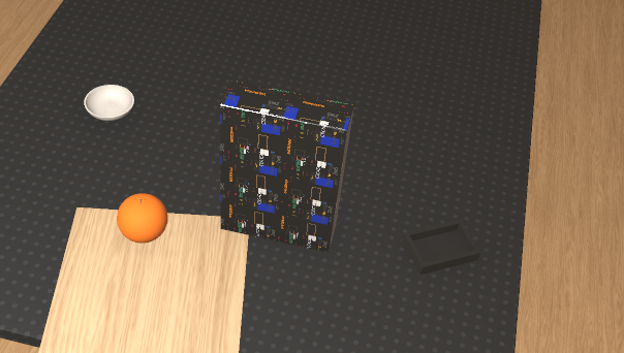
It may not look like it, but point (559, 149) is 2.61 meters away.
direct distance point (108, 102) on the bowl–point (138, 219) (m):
0.35
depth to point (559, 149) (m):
2.61
